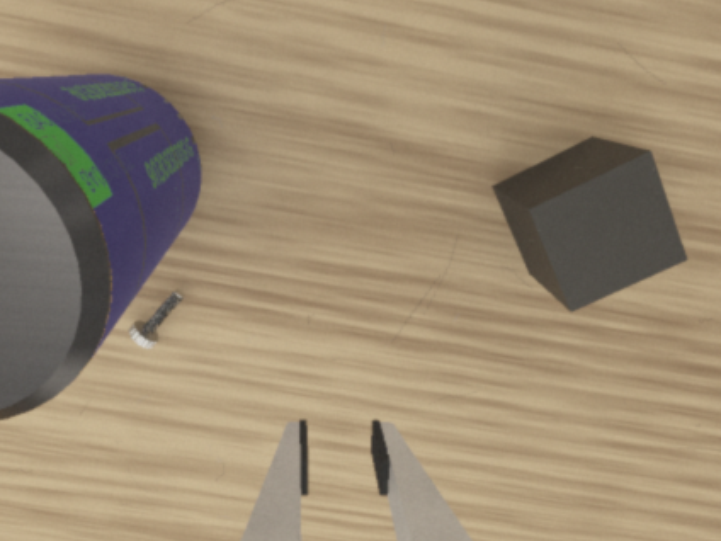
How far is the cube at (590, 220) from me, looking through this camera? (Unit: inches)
Somewhere near 7.9 inches.
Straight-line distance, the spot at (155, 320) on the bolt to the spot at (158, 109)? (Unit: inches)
Around 3.3 inches.
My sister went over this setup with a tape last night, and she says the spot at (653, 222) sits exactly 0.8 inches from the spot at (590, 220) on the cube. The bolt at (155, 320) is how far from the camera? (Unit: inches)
9.3 inches from the camera.
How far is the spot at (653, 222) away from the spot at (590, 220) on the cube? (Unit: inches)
According to the information above, 0.8 inches.
